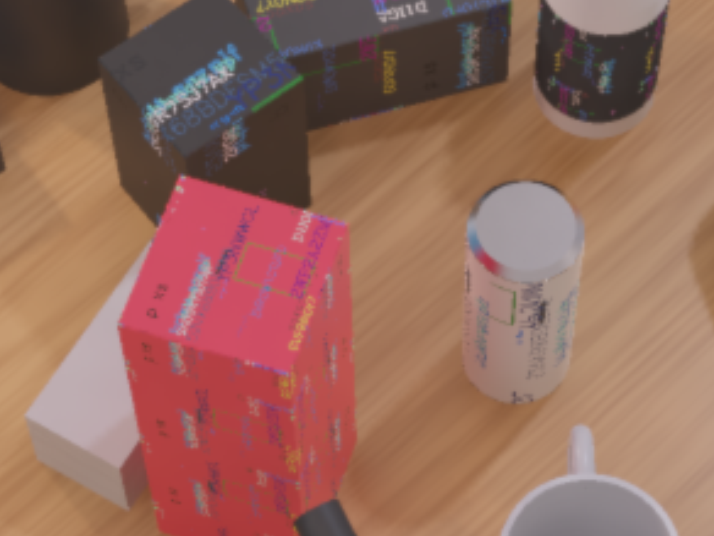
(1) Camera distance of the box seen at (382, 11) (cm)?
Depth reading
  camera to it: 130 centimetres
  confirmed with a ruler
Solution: 130cm
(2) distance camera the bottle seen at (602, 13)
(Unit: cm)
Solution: 125.2cm
